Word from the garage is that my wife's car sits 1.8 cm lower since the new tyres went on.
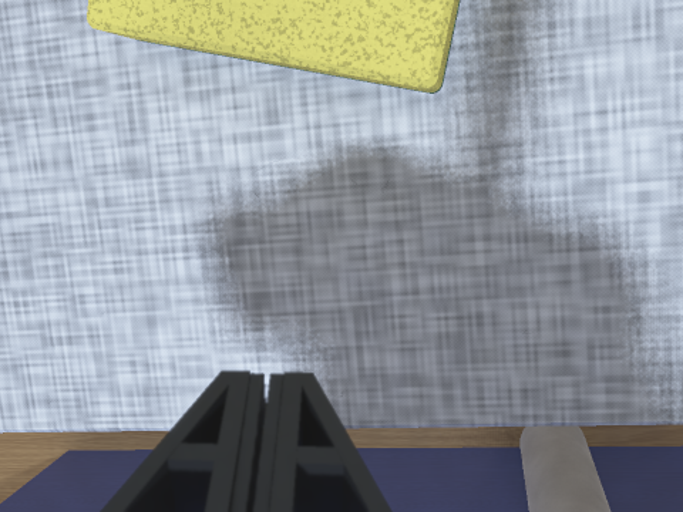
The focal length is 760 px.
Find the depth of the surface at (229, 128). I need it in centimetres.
25.4 centimeters

